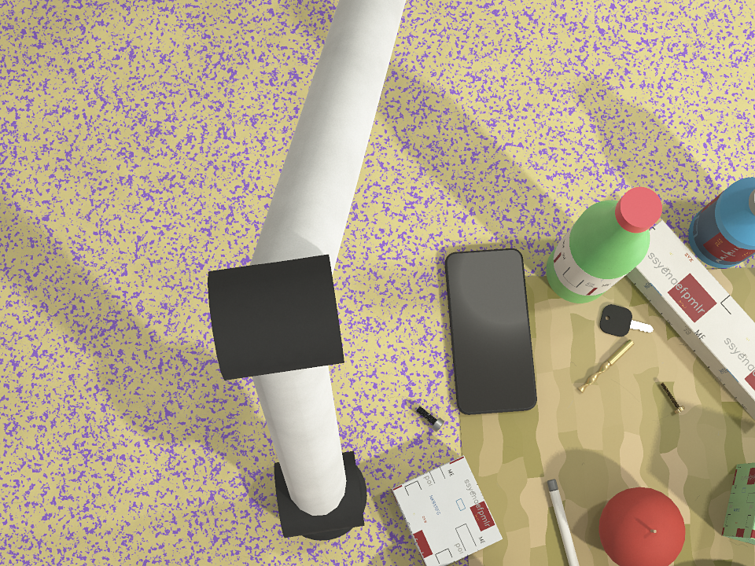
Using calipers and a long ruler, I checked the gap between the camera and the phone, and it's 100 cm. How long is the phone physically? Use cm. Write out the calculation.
Depth ≈ 100.0 cm (your figure)
Opposite edges: (483, 250), (497, 412)
Span in pixels = √((497 − 483)² + (412 − 250)²) = 163 px
Focal length ≈ 1140 px
True span = depth × span in pixels ÷ focal length = 100.0 × 163 ÷ 1140 = 14.3 cm
